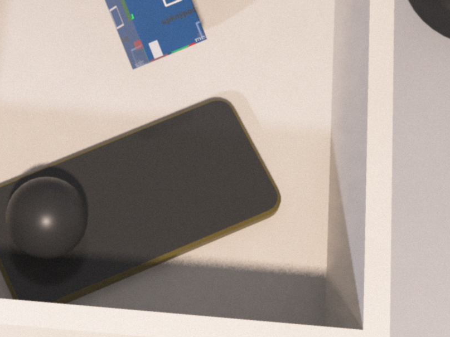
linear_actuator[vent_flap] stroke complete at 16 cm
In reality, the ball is 4.2 cm wide.
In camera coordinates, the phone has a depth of 80.5 cm.
